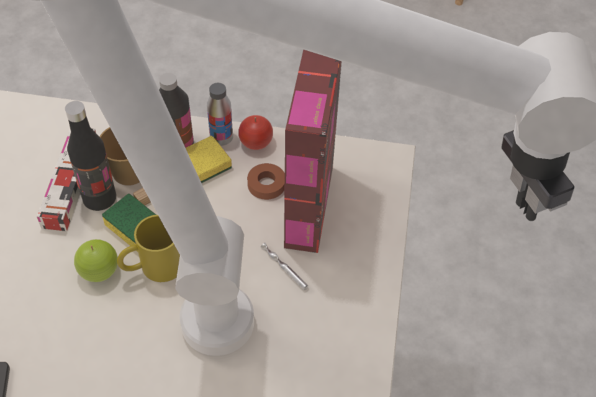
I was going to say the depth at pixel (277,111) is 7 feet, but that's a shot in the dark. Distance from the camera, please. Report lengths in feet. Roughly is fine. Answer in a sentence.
Pixel (277,111) sits 9 feet from the camera.

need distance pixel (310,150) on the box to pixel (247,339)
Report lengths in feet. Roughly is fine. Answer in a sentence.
As the crow flies, pixel (310,150) on the box to pixel (247,339) is 1 foot.

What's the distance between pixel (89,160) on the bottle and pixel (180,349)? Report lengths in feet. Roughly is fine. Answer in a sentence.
Taking depth into account, pixel (89,160) on the bottle and pixel (180,349) are 1 foot apart.

